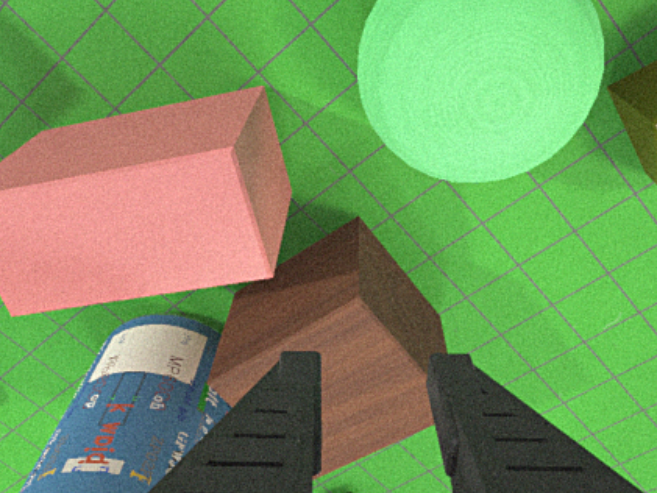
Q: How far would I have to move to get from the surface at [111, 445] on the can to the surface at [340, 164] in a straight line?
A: Around 97 mm, point to point.
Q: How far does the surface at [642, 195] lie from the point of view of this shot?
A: It's 175 mm away.
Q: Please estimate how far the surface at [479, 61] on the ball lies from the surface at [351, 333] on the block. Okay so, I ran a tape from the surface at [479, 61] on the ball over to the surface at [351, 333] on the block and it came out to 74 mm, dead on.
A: It's 74 mm, as stated.
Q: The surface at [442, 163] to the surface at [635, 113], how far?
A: 57 mm
